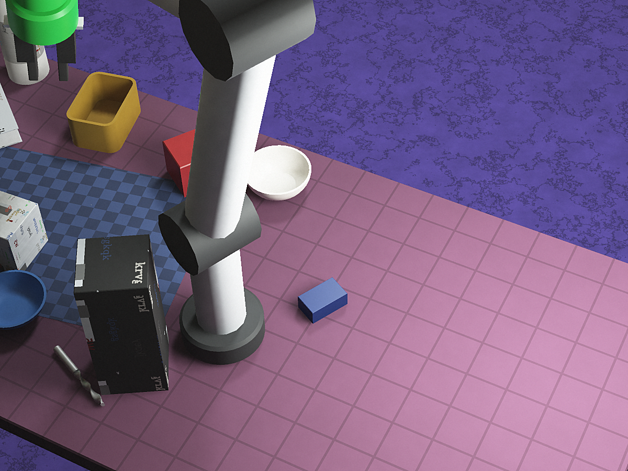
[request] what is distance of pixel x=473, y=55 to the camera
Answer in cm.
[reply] 313 cm
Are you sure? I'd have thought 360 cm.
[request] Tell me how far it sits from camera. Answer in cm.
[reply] 313 cm
